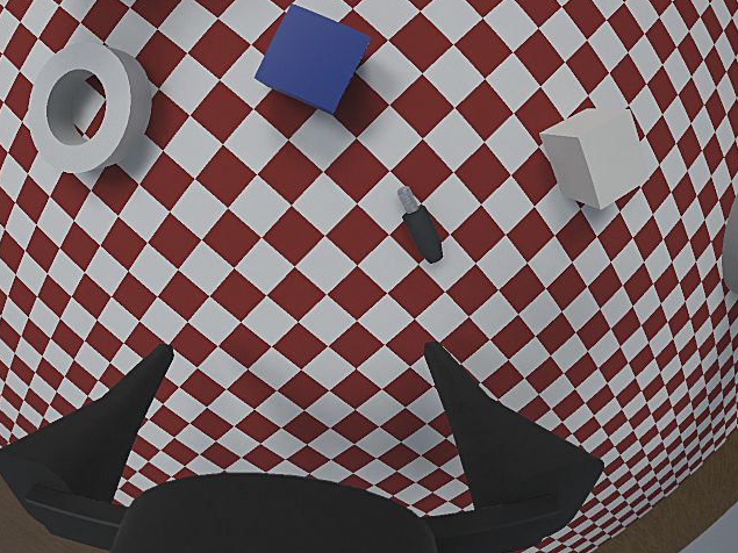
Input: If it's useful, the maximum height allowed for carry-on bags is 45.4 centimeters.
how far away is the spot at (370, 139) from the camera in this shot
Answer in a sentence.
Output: The spot at (370, 139) has a depth from the camera of 14.8 centimeters.
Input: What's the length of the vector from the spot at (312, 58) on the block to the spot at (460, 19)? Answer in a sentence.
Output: Between the spot at (312, 58) on the block and the spot at (460, 19), the distance is 7 centimeters.
